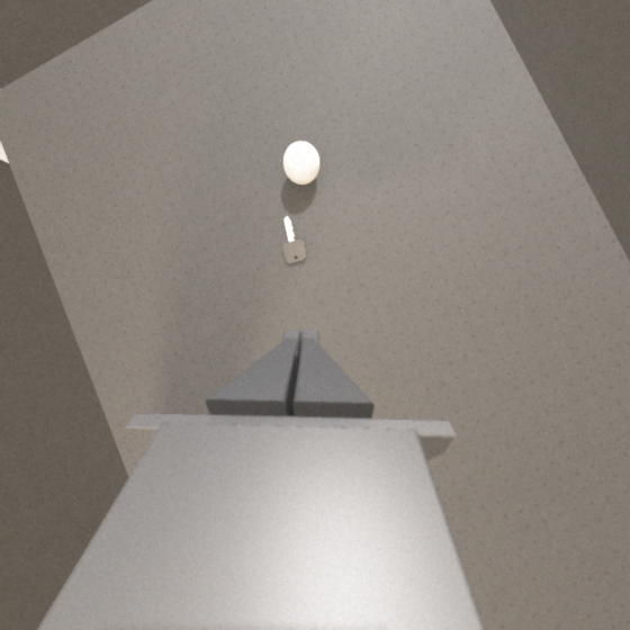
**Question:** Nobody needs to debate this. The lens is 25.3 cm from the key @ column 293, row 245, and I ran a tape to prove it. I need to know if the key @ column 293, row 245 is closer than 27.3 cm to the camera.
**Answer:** Yes

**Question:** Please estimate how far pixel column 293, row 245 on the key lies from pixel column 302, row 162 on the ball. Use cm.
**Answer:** 7.8

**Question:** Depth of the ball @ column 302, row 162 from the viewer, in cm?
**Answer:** 22.3

